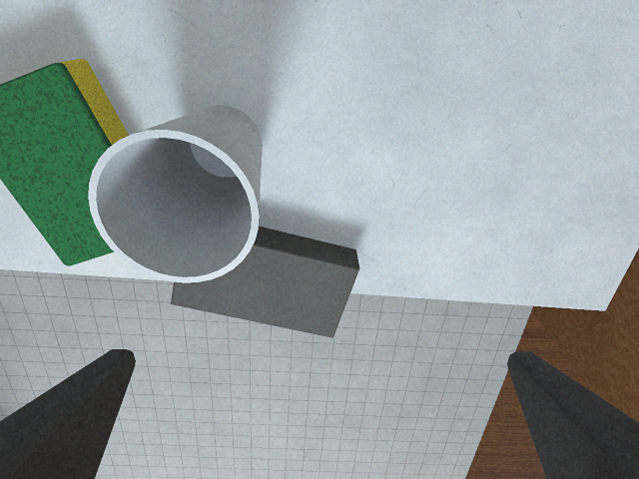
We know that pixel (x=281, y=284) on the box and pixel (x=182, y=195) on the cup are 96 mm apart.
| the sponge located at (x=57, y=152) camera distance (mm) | 245 |
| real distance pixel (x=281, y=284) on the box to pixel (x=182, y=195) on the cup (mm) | 96 |
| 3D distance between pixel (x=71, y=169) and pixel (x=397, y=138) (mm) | 208 |
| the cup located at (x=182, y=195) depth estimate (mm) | 246 |
